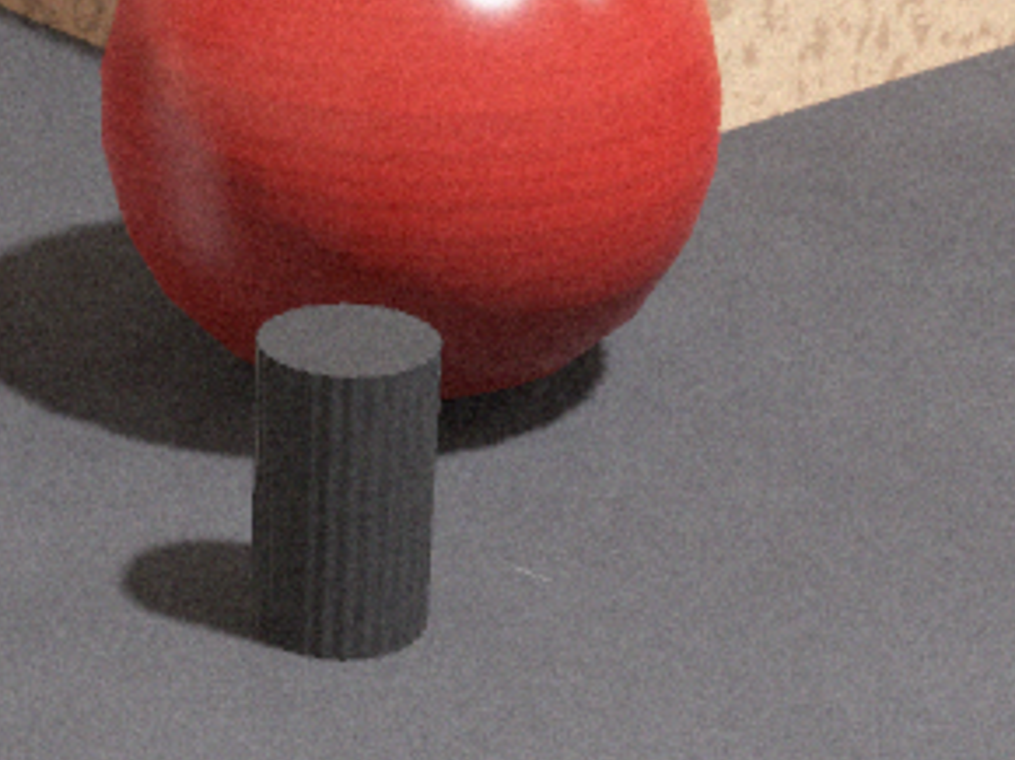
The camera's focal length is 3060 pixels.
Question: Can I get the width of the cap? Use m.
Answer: approx. 0.017 metres

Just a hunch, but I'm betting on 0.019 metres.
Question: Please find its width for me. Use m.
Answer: approx. 0.017 metres

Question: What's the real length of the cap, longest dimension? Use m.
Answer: approx. 0.034 metres

